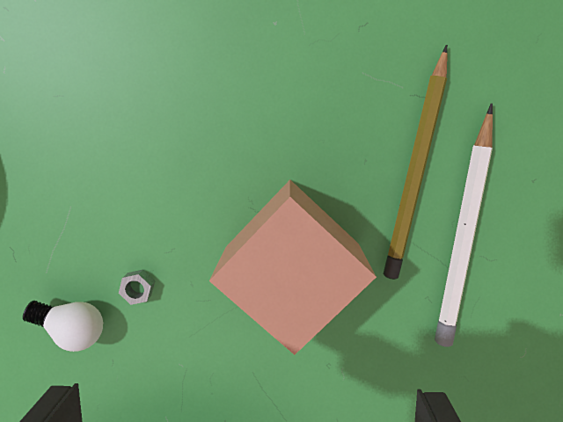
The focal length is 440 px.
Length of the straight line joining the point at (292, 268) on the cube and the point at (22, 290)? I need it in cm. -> ~16.5 centimeters
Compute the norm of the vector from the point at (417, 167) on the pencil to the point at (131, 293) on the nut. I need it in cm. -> ~16.8 centimeters
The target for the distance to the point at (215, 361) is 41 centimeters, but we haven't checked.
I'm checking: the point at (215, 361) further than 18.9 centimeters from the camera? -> yes
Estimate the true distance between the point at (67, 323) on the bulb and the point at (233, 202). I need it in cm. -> ~10.6 centimeters
